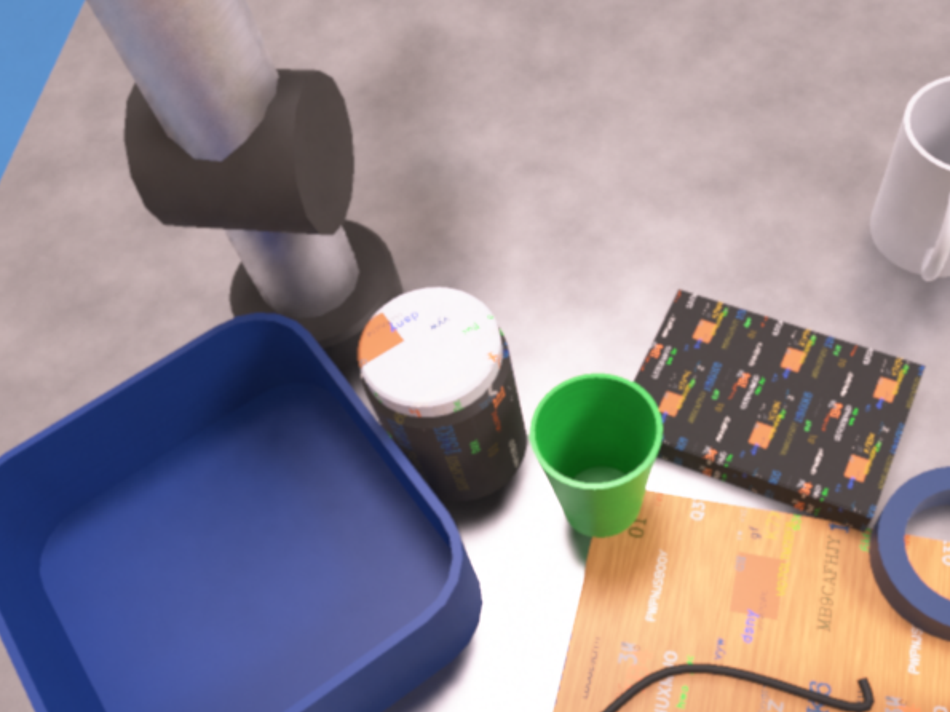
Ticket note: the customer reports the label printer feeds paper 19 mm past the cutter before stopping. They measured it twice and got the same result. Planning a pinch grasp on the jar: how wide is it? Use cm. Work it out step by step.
Distance ≈ 52.2 cm
Edge pixels: (382, 426), (512, 361)
Apparent size = sqrt((512 - 382)^2 + (426 - 361)^2) = 145 px
Focal length ≈ 900 px
Real size = distance * apparent size / focal length = 52.2 * 145 / 900 = 8.4 cm
